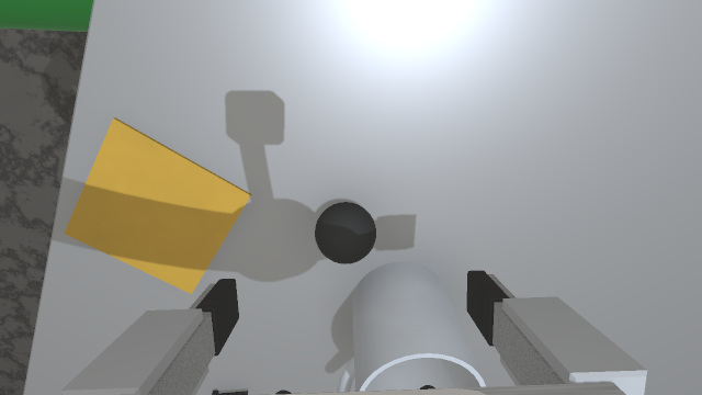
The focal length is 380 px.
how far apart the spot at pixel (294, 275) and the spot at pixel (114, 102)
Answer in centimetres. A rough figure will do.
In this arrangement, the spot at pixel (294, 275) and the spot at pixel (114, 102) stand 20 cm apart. Straight line: 20 cm.
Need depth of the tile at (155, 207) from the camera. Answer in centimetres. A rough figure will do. The camera is 31 cm from the tile at (155, 207).
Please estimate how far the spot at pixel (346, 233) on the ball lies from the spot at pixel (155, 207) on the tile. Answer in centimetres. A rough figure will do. I get 16 cm.
